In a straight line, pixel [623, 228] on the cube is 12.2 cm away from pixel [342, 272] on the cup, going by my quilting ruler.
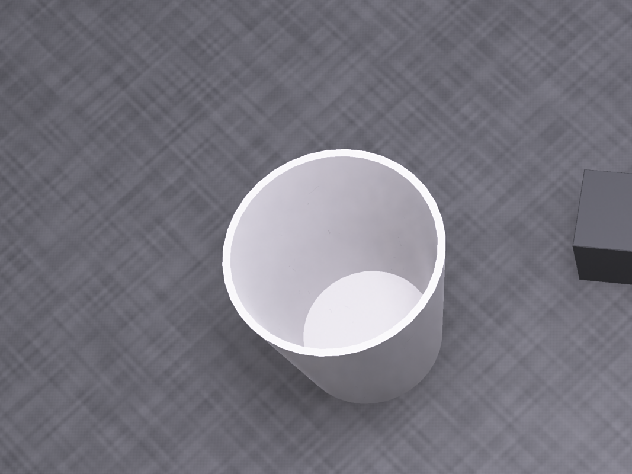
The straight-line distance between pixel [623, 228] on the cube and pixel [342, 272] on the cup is 12.2 cm.
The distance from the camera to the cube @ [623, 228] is 92.8 cm.
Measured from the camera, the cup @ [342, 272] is 97.3 cm away.
